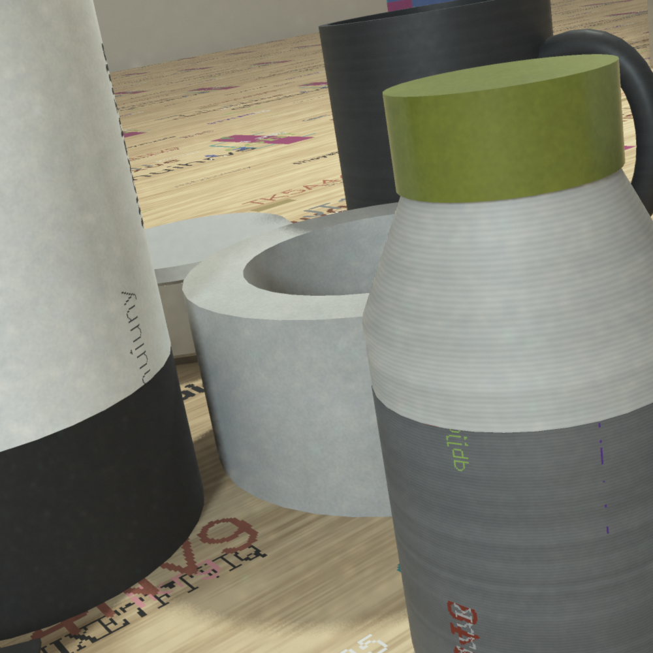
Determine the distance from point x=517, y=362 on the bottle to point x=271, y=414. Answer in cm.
Close to 11.3 centimetres.
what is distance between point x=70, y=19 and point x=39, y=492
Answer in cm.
Roughly 9.3 centimetres in a straight line.
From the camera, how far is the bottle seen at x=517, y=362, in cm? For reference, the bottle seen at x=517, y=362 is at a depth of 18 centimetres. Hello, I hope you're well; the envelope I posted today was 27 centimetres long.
The stated value is 18 centimetres.
